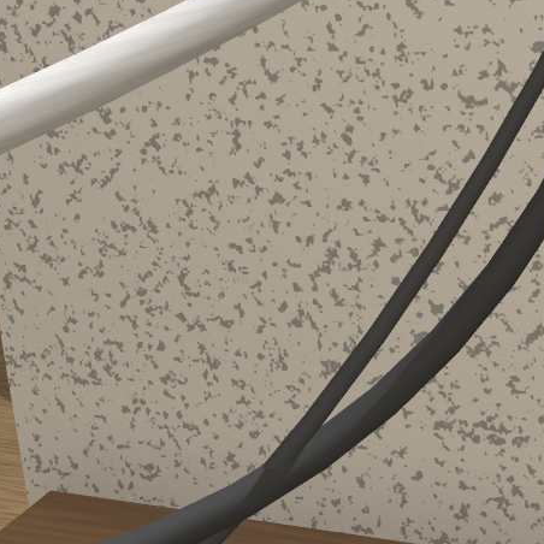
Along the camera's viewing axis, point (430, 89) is 595 mm out.
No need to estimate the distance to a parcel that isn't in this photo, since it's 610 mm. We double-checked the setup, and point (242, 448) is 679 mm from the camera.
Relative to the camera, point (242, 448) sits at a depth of 679 mm.
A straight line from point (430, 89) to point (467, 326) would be 276 mm long.
